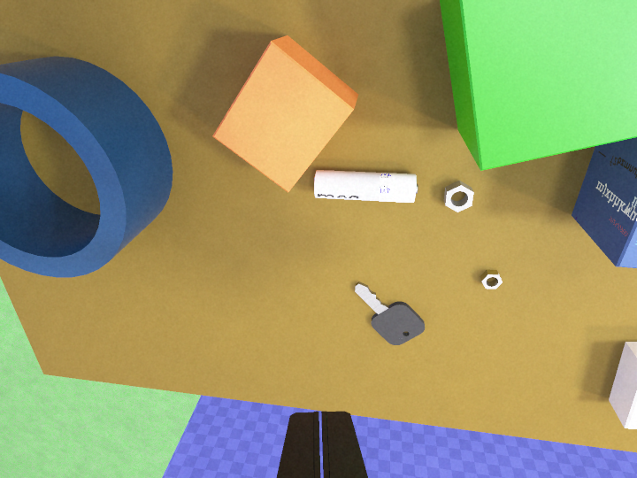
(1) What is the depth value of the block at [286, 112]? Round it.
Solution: ~0.17 m
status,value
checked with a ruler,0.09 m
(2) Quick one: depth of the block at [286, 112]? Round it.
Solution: 0.09 m
